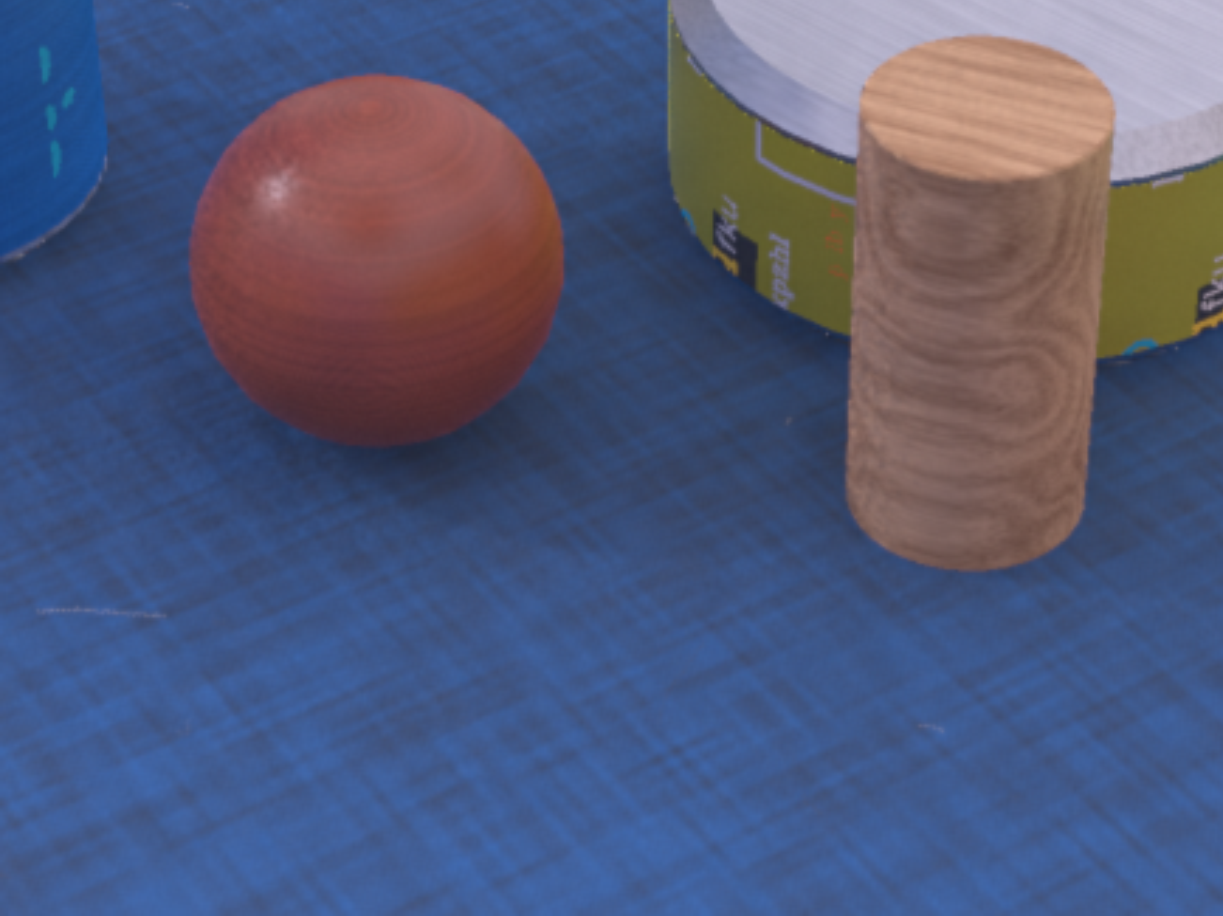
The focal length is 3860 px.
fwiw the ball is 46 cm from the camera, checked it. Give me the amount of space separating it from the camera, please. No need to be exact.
46 cm
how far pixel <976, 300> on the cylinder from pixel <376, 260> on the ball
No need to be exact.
7 cm
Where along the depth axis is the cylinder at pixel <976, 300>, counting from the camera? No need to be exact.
45 cm
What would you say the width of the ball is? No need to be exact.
5 cm
